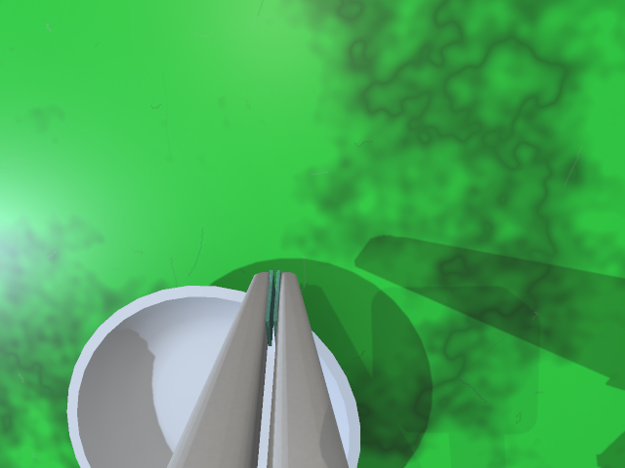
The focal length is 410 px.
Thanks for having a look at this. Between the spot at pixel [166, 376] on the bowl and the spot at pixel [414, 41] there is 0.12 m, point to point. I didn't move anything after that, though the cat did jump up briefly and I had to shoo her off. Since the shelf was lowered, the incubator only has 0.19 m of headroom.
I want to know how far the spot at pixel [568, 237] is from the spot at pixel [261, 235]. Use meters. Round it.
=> 0.09 m
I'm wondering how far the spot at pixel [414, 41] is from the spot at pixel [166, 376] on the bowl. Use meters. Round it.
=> 0.12 m
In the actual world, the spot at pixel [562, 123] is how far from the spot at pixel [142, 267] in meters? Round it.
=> 0.13 m
